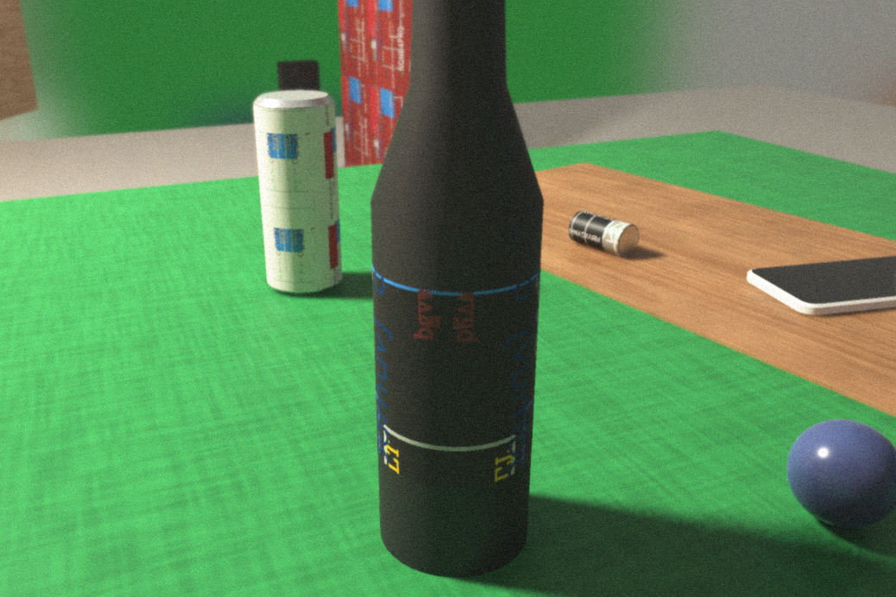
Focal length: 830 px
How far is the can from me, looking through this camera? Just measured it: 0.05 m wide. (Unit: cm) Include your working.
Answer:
Actual size = 5.0 cm (your figure)
Edges: (260, 194), (338, 191)
Size in pixels = √((338 - 260)² + (194 - 191)²) = 78 px
Distance from the camera = focal length × actual size / size in pixels = 830 × 5.0 / 78 = 53.2 cm
